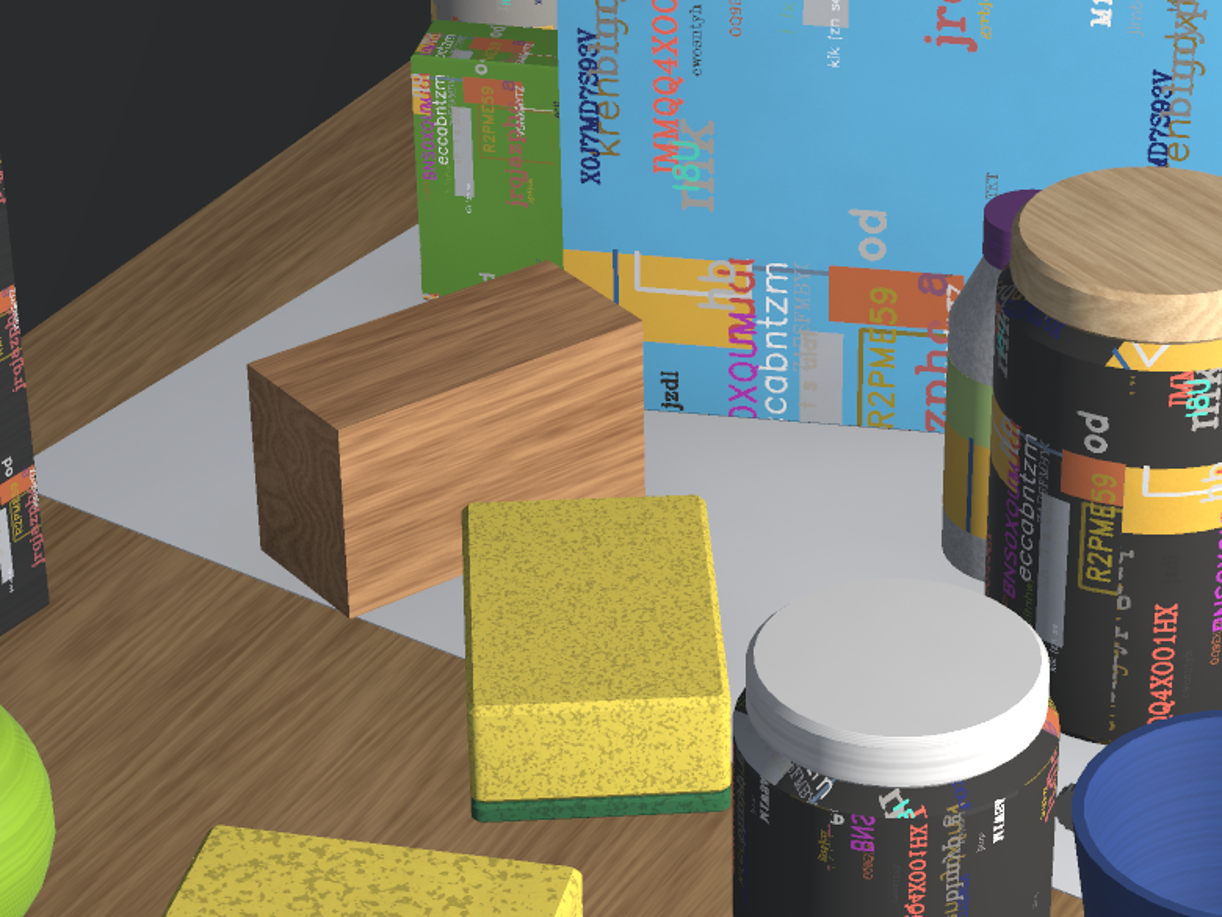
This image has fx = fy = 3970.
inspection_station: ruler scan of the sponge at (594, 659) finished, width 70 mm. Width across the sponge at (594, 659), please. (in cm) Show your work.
Physical size ~ 7.0 cm (as stated)
Answer: 7.0 cm
